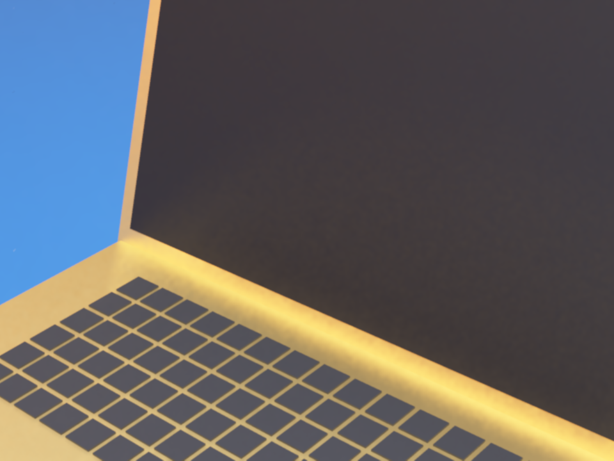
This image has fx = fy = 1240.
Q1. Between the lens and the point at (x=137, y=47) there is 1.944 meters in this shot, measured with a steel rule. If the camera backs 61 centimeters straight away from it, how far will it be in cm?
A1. 255.4

